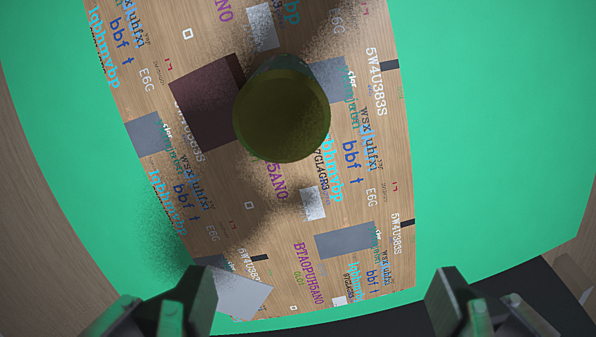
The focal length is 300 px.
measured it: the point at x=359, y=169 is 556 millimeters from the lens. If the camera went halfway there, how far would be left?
278 millimeters.
